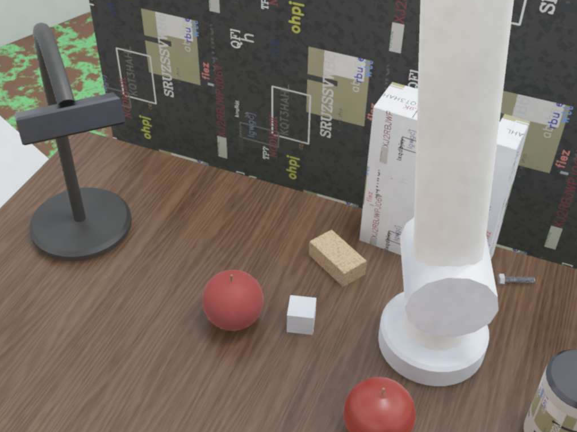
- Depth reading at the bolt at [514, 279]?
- 100.7cm
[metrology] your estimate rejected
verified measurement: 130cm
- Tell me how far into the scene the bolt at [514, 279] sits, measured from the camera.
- 130cm
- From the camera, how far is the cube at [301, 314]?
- 120.2cm
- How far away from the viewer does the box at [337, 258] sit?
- 129.8cm
